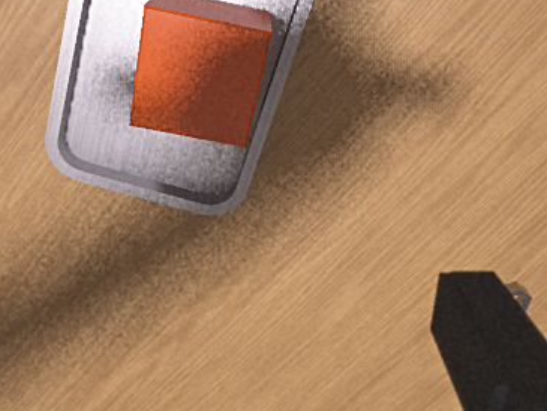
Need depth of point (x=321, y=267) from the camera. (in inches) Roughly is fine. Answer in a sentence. Point (x=321, y=267) has a depth from the camera of 13 inches.
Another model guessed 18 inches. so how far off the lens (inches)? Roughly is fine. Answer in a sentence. Point (x=321, y=267) has a depth from the camera of 13 inches.
